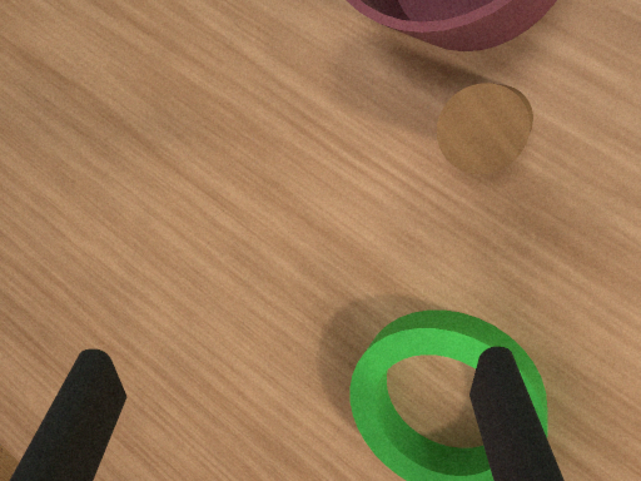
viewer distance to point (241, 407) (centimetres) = 35.9
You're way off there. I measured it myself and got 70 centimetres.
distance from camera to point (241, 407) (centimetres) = 70
